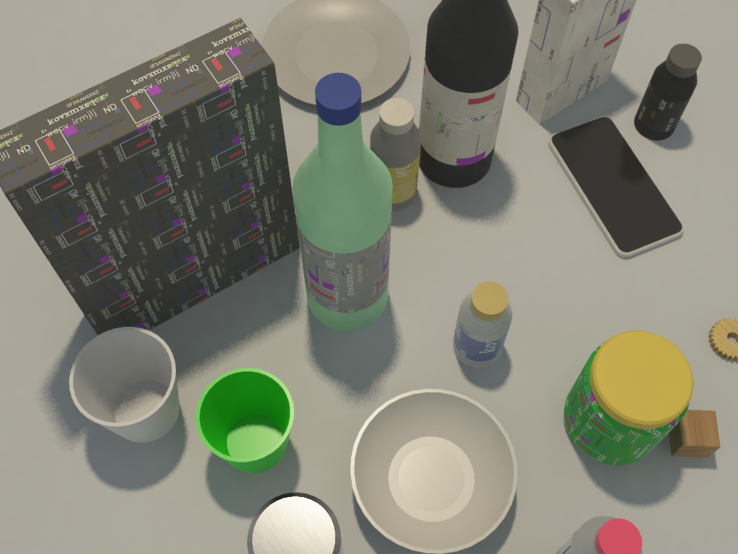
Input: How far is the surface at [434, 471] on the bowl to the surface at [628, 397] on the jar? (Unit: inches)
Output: About 7.1 inches, straight-line.
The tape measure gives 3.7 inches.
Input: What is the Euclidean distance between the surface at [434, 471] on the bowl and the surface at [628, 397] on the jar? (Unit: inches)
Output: From what you told me, 3.7 inches.
